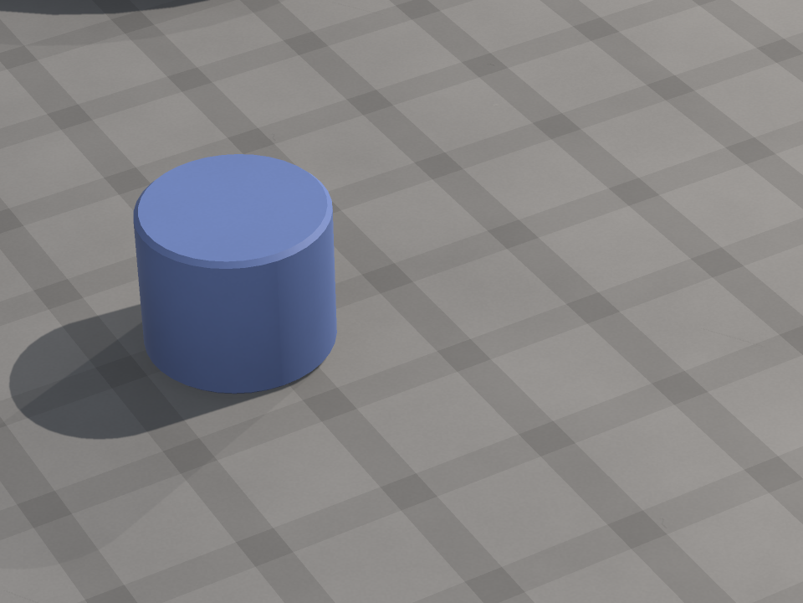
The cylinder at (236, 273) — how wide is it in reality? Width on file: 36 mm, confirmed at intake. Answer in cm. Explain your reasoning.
Physical size = 3.6 cm (from the question)
There's nothing to calculate: the width is 3.6 cm.
